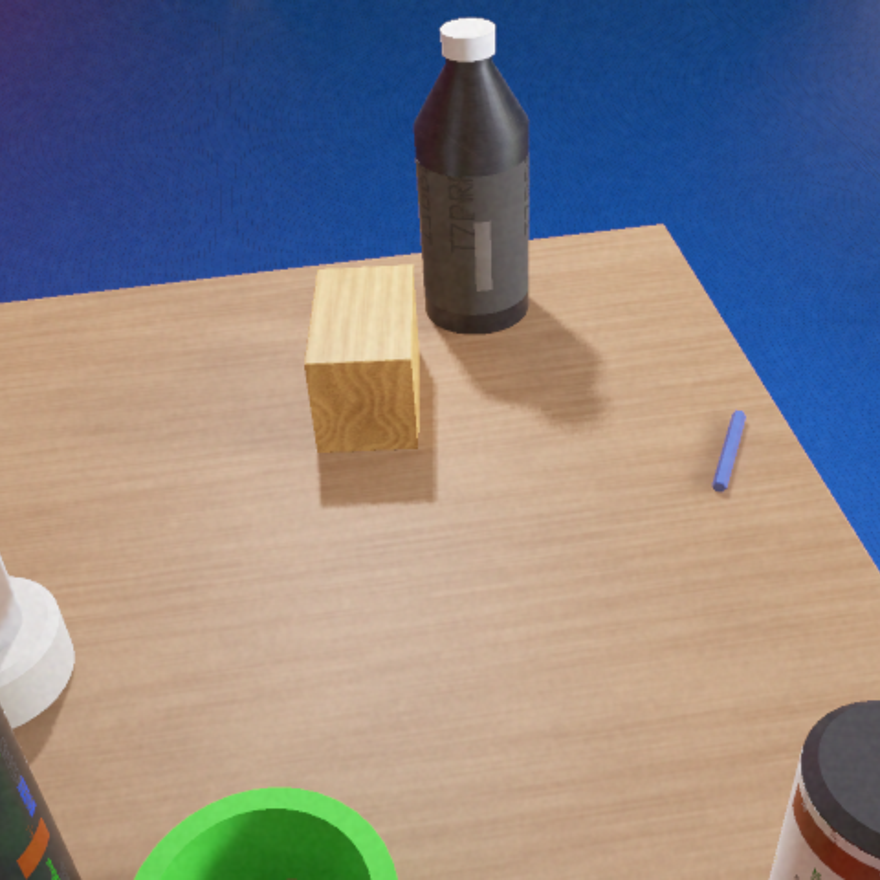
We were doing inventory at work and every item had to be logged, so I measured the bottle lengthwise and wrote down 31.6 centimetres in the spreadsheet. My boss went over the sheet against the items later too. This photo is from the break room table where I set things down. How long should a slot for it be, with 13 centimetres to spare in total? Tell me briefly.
That comes to 44.6 centimetres.
